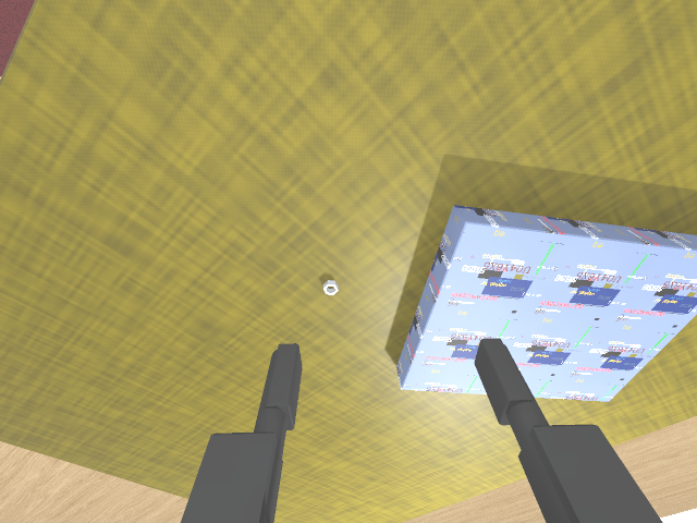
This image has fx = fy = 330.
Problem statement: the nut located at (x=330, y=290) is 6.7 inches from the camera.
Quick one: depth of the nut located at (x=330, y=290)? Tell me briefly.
The depth is 6.7 inches.
